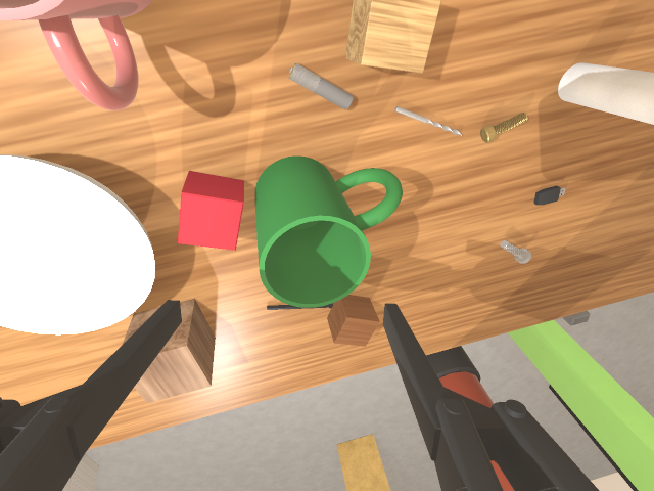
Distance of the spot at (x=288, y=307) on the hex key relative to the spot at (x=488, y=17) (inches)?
That's roughly 11 inches.
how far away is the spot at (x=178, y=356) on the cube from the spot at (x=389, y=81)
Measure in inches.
About 10.3 inches, straight-line.
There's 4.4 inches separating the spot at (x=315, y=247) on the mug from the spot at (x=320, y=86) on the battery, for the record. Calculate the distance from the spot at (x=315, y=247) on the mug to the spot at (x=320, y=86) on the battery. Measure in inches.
It's 4.4 inches.
